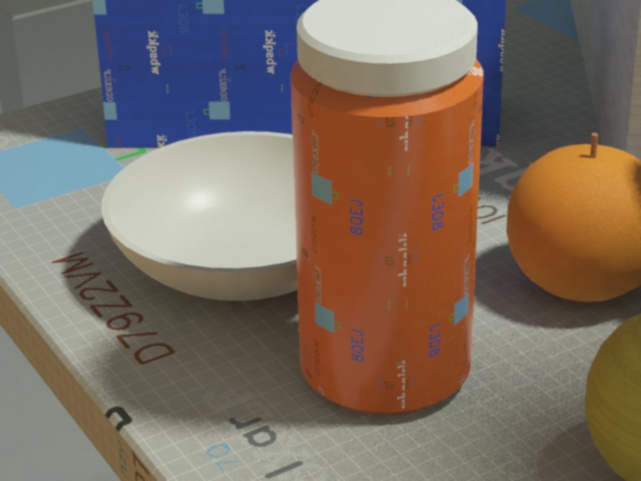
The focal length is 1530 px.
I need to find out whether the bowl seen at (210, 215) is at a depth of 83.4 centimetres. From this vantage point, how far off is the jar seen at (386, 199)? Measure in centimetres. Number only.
51.5
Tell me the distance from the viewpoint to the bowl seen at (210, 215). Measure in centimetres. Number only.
68.6
